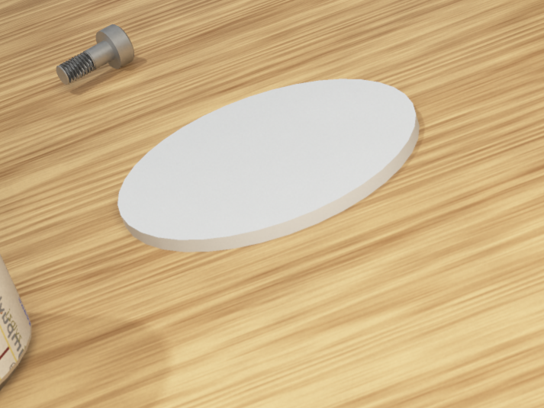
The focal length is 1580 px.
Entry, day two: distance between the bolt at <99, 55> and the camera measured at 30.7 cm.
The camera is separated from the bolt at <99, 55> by 30.7 cm.
